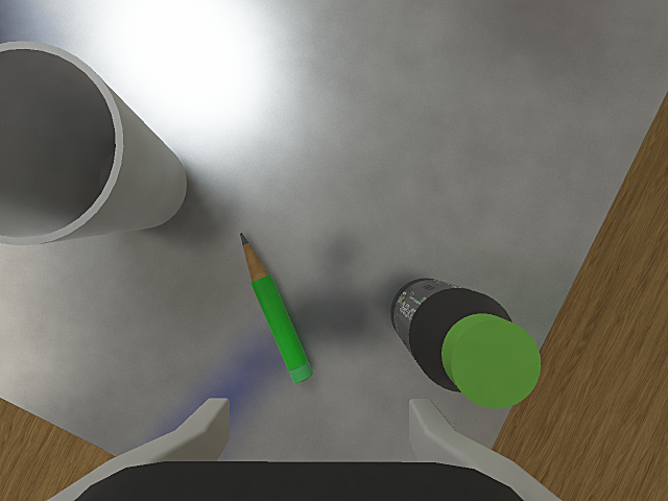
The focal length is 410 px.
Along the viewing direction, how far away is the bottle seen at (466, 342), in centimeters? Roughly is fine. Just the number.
14
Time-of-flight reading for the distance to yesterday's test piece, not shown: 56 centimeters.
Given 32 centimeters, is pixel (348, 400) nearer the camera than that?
Yep.
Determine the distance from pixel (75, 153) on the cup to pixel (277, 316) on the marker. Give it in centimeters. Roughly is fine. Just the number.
14
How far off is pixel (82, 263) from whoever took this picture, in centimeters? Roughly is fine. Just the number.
25
